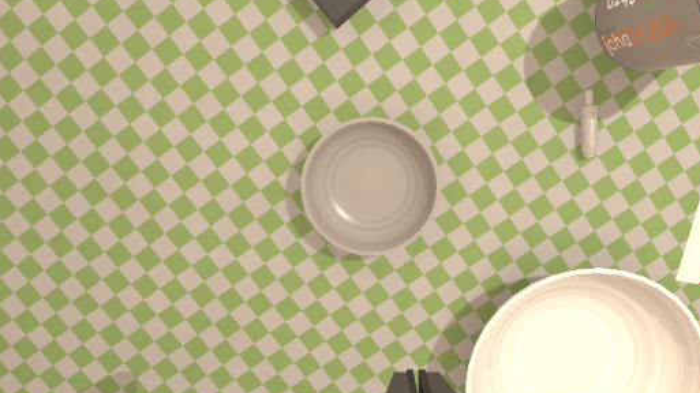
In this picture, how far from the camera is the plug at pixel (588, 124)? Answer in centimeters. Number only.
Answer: 31.2
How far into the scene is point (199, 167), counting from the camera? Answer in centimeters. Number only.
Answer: 33.8
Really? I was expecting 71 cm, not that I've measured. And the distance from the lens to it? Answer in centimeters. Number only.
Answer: 33.8
